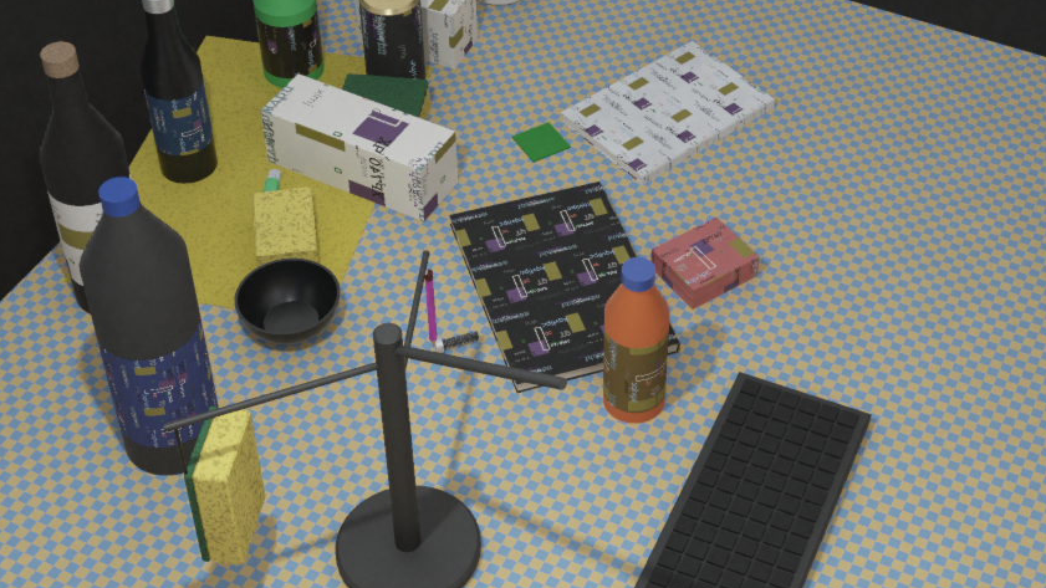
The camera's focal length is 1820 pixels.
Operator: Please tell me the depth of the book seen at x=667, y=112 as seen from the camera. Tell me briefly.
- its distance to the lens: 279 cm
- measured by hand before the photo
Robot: It's 279 cm.
